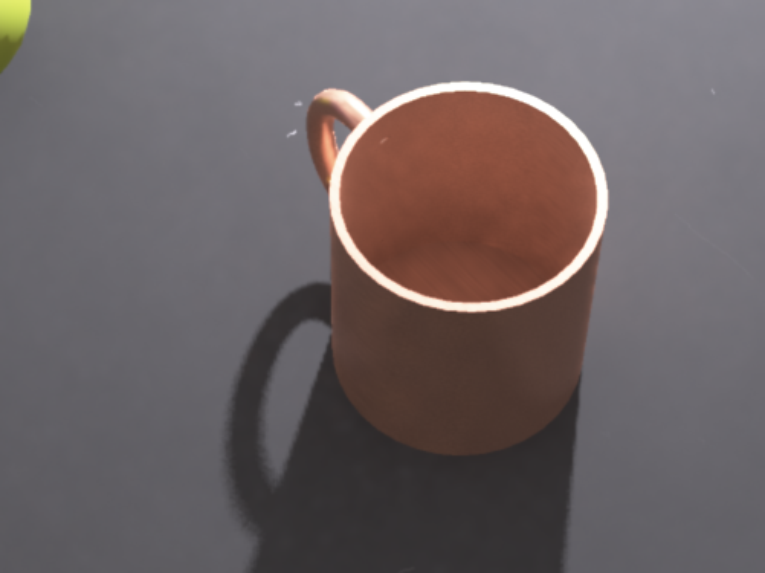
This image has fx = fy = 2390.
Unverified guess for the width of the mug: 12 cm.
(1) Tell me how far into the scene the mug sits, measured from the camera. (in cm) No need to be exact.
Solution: 88 cm
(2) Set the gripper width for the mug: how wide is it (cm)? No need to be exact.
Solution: 9 cm
